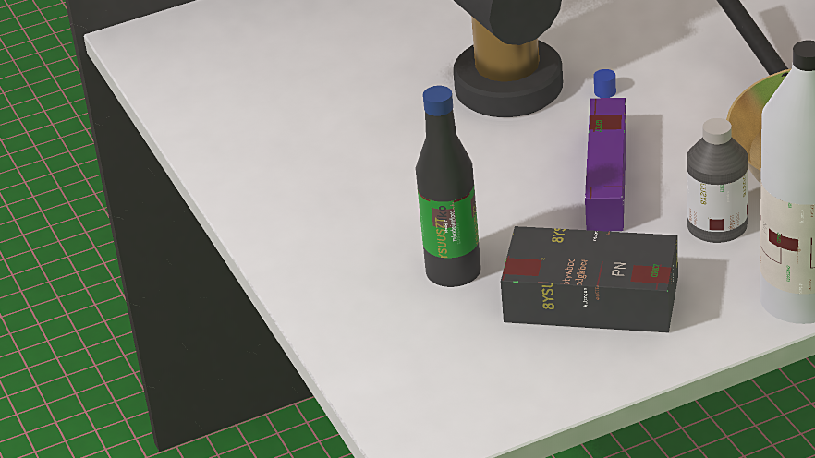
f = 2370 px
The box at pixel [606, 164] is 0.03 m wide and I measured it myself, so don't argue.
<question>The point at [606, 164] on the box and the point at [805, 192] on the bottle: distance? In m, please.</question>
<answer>0.23</answer>
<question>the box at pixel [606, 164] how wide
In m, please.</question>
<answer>0.03</answer>
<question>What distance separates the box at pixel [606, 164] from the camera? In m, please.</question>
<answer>1.88</answer>
